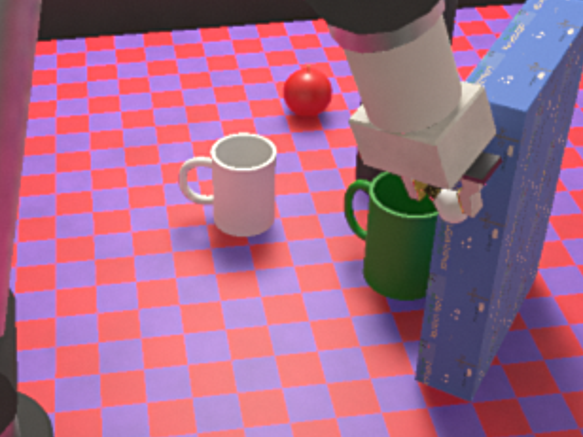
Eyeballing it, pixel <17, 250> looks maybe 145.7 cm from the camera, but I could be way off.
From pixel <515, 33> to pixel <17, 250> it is 54.8 cm.
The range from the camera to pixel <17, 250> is 105.1 cm.
